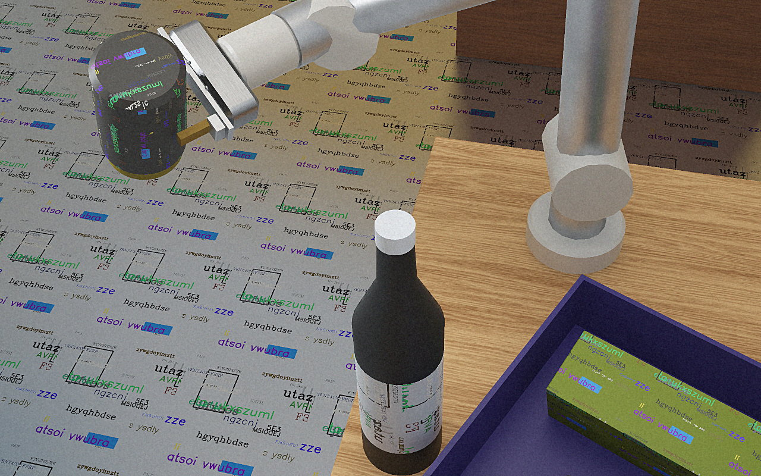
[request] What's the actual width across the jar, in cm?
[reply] 8.2
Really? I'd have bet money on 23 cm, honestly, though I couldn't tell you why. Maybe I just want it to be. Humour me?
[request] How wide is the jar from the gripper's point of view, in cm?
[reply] 8.2
